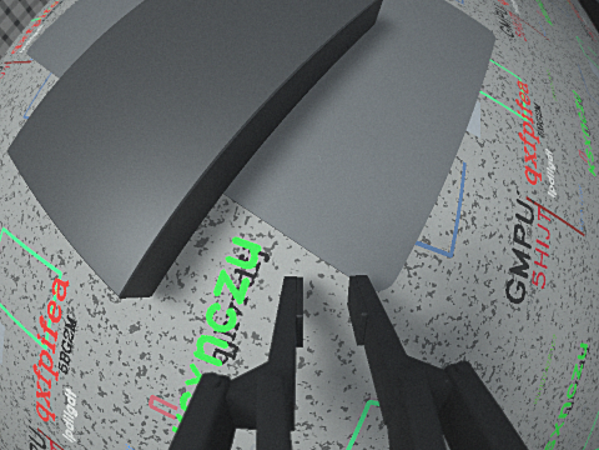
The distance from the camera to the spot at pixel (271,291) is 13 centimeters.
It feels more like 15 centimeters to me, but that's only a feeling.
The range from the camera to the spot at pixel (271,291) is 13 centimeters.
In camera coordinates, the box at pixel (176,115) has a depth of 11 centimeters.
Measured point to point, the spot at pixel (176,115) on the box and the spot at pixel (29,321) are 16 centimeters apart.
